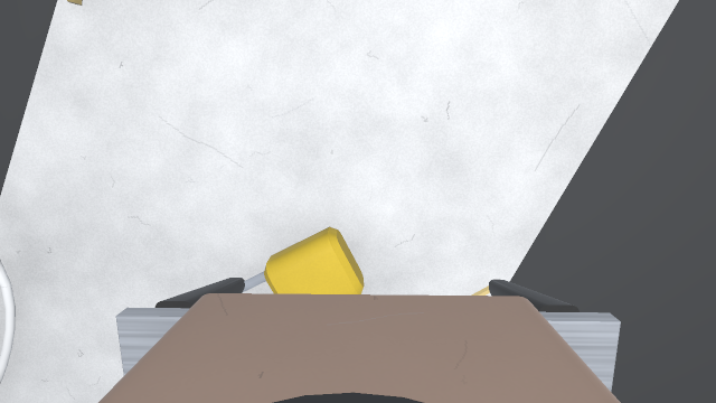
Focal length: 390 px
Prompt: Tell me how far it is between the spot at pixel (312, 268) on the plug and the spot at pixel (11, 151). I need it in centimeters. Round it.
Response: About 14 centimetres apart.

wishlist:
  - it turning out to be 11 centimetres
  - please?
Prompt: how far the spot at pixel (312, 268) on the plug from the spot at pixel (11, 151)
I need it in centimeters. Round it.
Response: That's roughly 14 centimetres.

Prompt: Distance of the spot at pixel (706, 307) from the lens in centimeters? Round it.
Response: It's roughly 19 centimetres from the lens.

